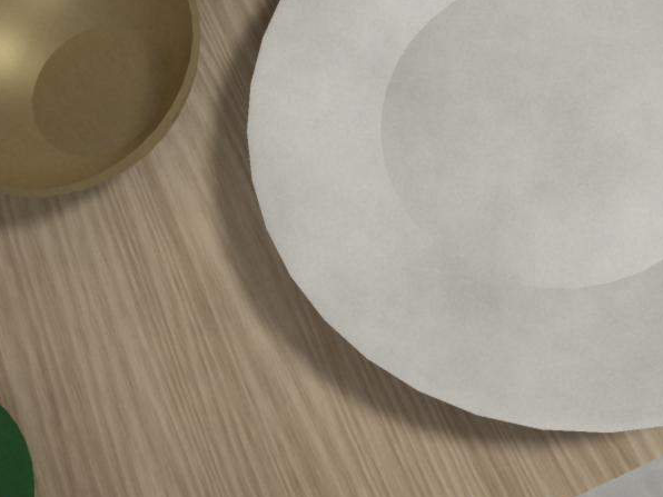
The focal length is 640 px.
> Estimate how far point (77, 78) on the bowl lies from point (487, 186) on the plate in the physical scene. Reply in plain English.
The segment joining point (487, 186) on the plate and point (77, 78) on the bowl has a length of 182mm.
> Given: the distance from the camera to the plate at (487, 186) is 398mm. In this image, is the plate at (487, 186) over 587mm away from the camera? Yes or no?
no
